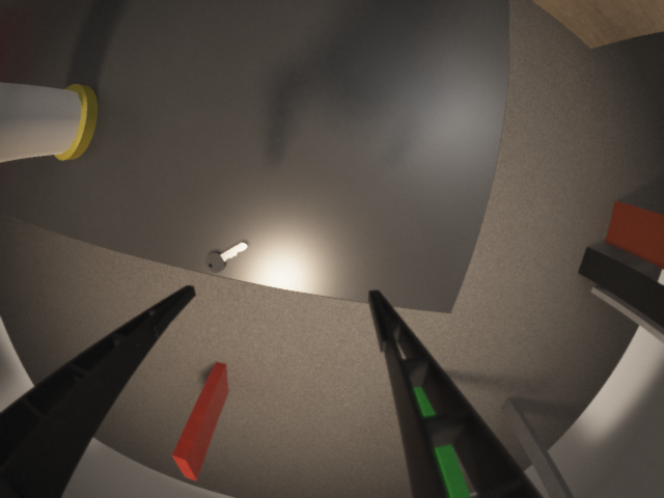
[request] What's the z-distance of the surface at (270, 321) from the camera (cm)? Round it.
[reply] Roughly 129 cm.
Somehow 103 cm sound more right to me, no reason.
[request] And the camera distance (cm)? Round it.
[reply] Roughly 129 cm.
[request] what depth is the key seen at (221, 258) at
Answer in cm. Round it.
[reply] Roughly 22 cm.
